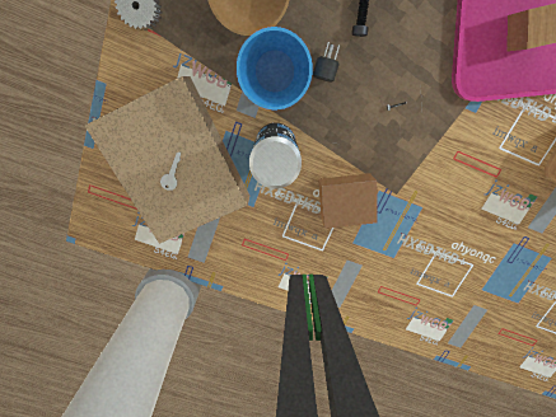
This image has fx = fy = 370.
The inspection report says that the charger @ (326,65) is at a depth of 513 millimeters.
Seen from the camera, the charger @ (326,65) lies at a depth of 513 millimeters.
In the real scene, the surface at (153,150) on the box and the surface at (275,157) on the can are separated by 204 millimeters, point to point.
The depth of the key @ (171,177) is 544 millimeters.
